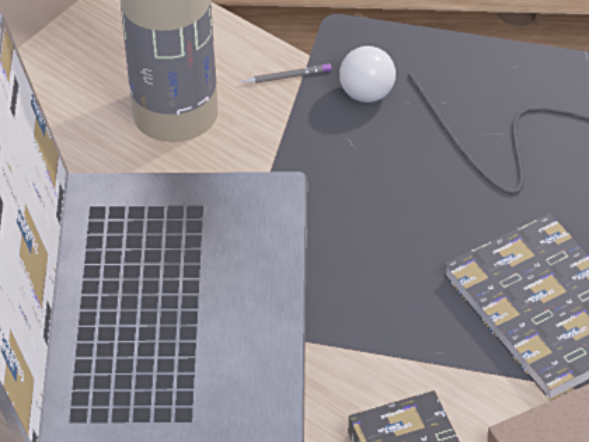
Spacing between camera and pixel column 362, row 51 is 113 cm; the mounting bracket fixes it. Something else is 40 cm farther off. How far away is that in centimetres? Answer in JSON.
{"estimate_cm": 153}
